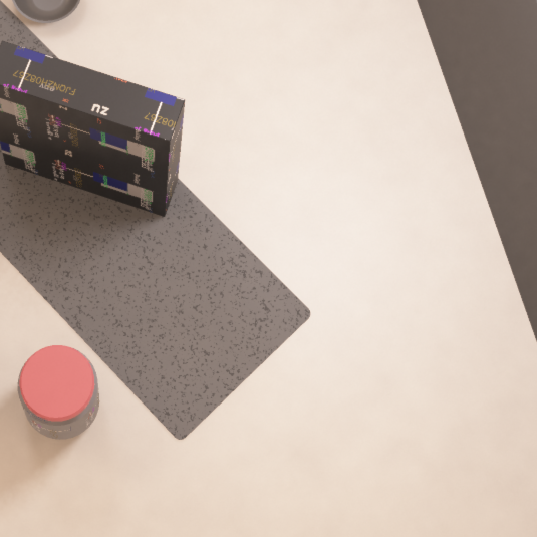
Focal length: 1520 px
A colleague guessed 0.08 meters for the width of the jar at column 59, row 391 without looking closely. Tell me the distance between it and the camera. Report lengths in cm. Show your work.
True span ≈ 8.5 cm
Opposite edges: (22, 404), (97, 379)
Span in pixels = √((97 − 22)² + (404 − 379)²) = 79 px
Distance = focal length × true span / span in pixels = 1520 × 8.5 / 79 = 163.5 cm
